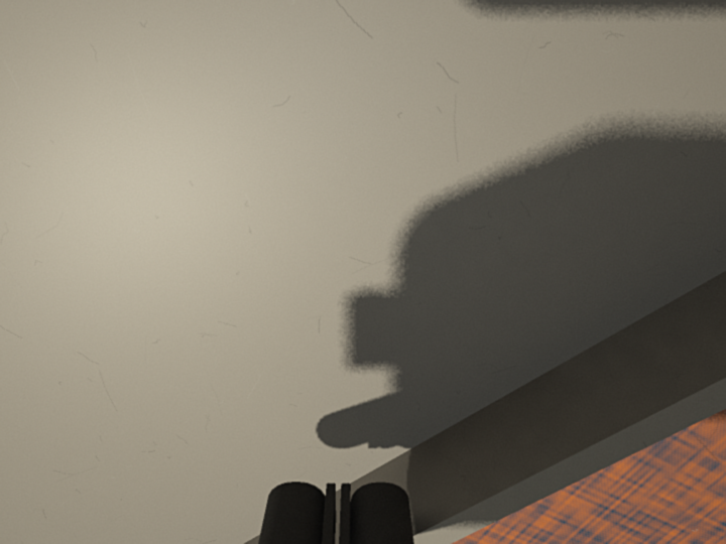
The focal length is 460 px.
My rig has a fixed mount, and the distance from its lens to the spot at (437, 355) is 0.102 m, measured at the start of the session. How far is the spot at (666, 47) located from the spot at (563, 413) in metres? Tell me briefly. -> Straight line: 0.069 m.
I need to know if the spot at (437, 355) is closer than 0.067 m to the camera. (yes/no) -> No.
